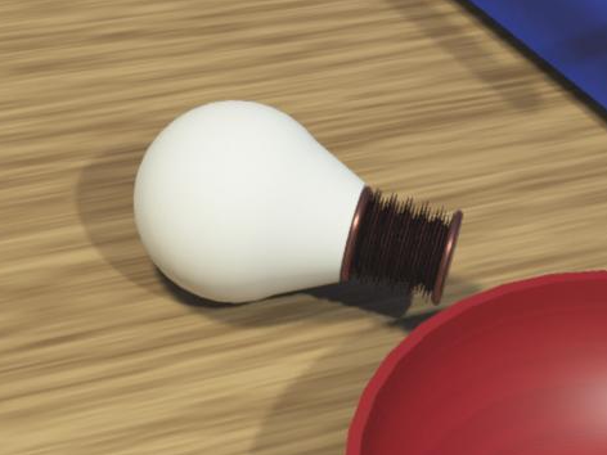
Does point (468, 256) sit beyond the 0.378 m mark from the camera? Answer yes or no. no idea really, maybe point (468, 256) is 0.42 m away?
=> Yes.
